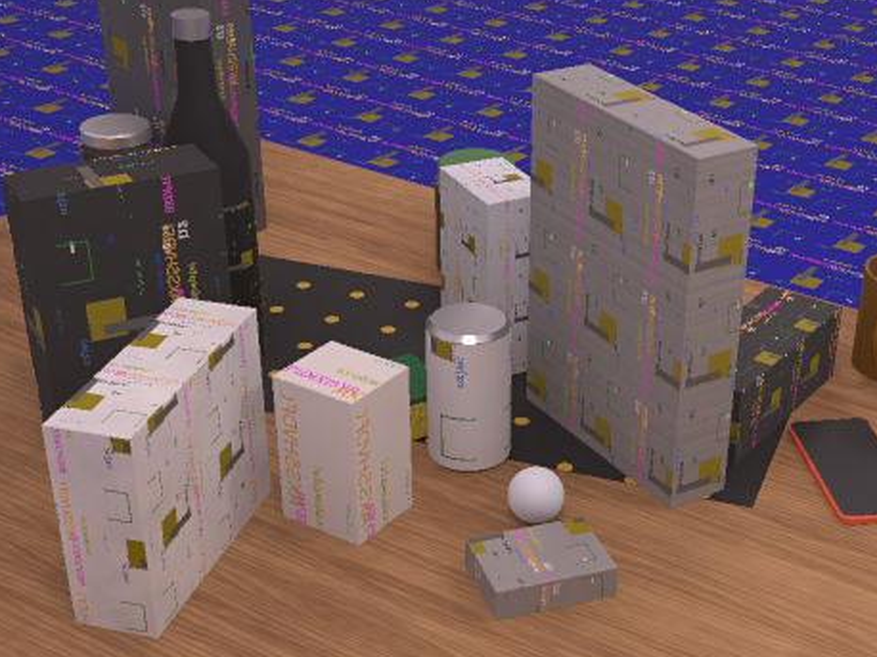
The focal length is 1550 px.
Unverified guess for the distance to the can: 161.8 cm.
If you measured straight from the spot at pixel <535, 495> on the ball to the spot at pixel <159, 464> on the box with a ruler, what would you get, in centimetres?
28 cm
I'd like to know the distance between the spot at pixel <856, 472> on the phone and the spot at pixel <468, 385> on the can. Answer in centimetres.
32.1 cm
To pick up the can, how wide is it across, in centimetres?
6.4 cm
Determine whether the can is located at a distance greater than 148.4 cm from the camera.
no
